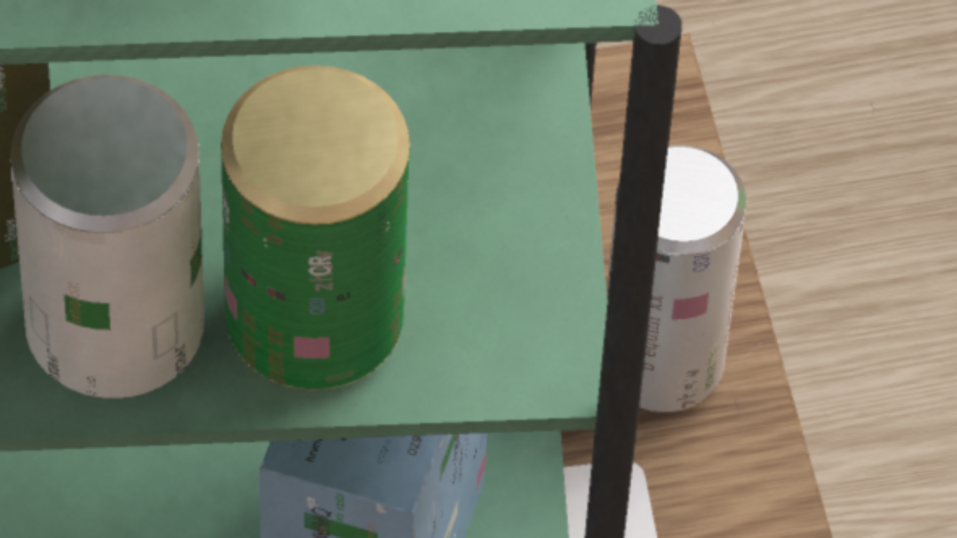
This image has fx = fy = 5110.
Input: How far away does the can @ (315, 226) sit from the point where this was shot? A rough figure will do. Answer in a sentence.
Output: In camera coordinates, the can @ (315, 226) has a depth of 1.8 m.
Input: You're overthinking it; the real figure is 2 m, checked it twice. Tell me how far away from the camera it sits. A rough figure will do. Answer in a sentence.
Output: The depth at the can @ (315, 226) is 2 m.
